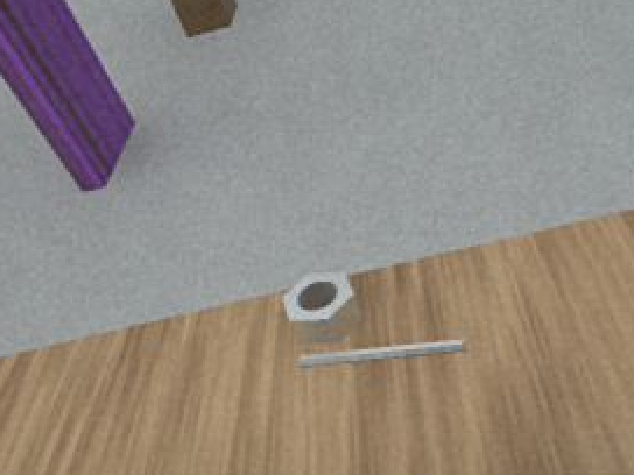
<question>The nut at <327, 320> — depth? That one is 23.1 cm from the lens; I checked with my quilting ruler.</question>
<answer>23.1 cm.</answer>
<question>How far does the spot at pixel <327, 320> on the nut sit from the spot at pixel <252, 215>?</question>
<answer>About 162.8 cm.</answer>
